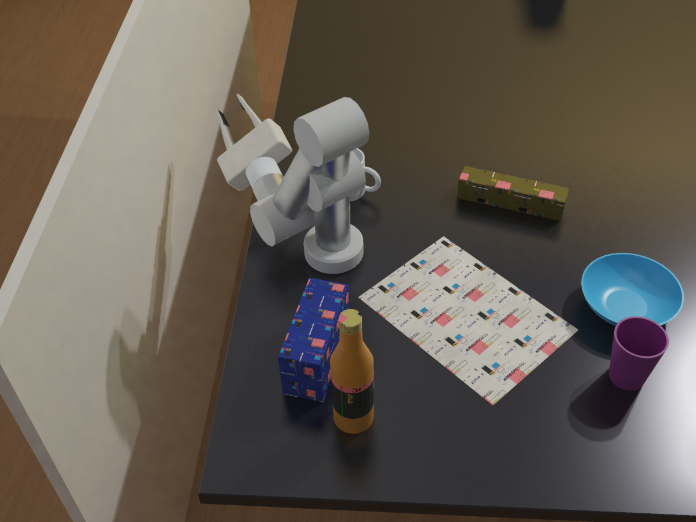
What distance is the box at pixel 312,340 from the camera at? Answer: About 123.7 cm
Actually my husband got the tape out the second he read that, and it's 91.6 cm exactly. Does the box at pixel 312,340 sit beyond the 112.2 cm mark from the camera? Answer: No
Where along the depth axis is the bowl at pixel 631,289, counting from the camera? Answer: About 104.4 cm
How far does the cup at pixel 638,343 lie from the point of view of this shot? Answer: About 94.6 cm
